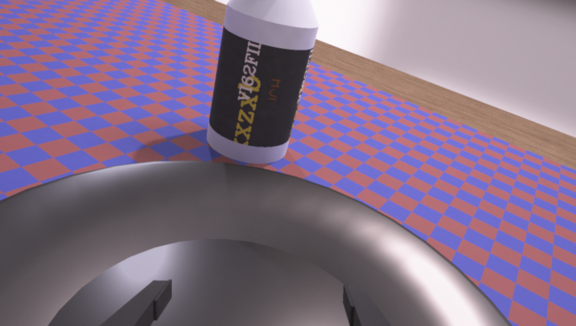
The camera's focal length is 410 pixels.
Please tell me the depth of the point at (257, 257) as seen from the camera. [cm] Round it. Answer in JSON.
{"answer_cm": 23}

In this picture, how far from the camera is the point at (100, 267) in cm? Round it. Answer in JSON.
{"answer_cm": 20}

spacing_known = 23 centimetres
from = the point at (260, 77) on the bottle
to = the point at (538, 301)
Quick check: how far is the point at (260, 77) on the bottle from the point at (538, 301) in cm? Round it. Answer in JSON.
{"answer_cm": 23}

